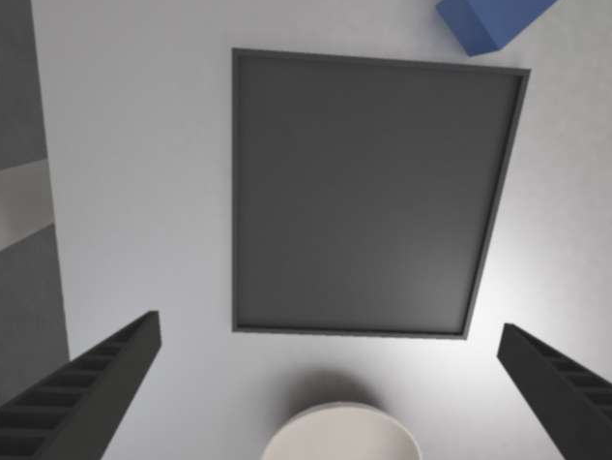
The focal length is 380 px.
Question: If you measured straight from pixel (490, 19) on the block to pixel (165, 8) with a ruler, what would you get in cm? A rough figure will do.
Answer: approximately 26 cm

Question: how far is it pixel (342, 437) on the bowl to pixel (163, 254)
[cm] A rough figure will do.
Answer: approximately 32 cm

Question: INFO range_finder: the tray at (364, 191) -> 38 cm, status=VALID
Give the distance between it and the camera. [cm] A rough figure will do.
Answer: 38 cm

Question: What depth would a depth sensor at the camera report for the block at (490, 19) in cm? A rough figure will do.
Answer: approximately 29 cm

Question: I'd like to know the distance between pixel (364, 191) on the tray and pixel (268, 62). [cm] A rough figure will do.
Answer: approximately 15 cm

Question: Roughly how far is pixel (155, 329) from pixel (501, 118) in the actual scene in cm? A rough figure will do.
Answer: approximately 36 cm

